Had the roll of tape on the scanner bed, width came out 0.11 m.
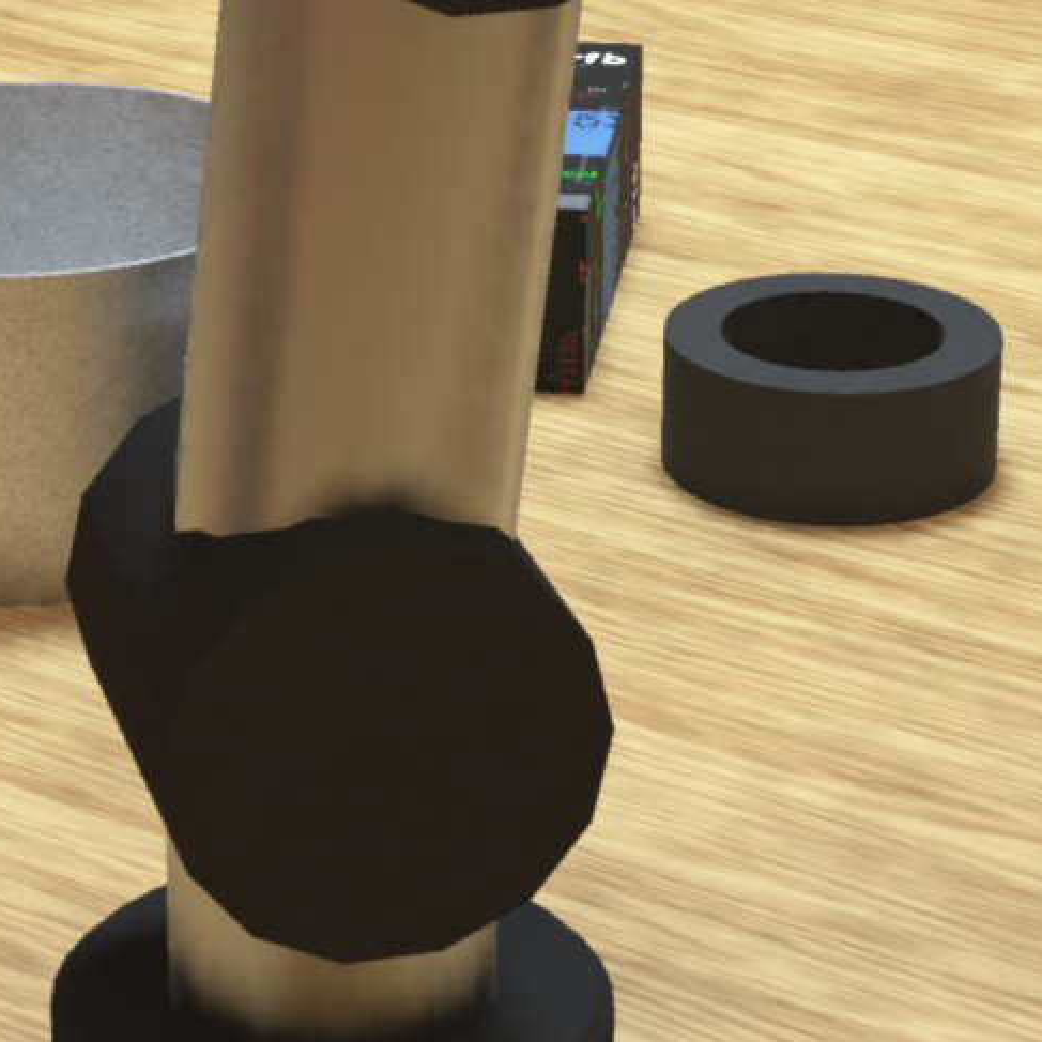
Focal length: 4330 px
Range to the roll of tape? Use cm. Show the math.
Real size ≈ 11.0 cm, as given
Opposite edges: (662, 394), (998, 404)
Size in the image = √((998 − 662)² + (404 − 394)²) = 336 px
Depth = focal length × real size ÷ size in the image = 4330 × 11.0 ÷ 336 = 141.8 cm
